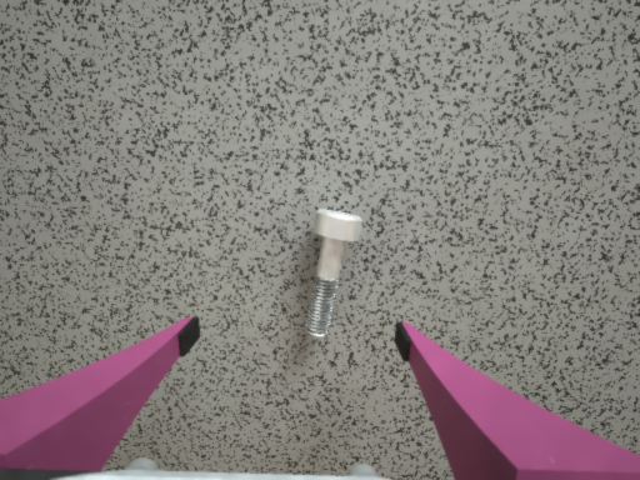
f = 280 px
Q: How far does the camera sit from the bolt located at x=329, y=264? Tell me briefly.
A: The bolt located at x=329, y=264 sits about 134 millimetres away.
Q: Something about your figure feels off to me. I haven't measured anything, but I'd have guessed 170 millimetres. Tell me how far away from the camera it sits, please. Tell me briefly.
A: About 134 millimetres from the camera.
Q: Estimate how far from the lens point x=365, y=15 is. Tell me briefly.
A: Close to 130 millimetres.
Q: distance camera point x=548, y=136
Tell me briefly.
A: I'd say 136 millimetres.
